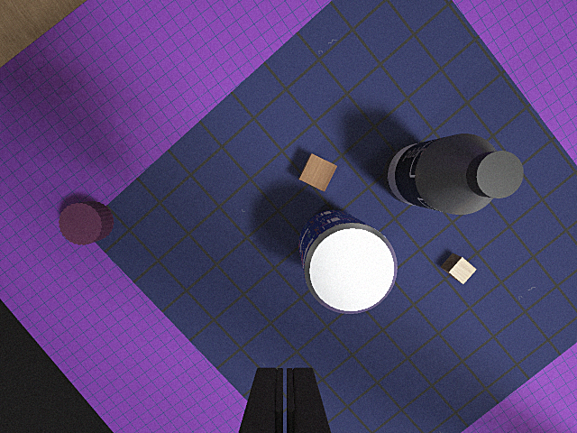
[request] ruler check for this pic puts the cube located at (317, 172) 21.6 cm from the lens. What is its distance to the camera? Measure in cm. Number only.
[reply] 21.6
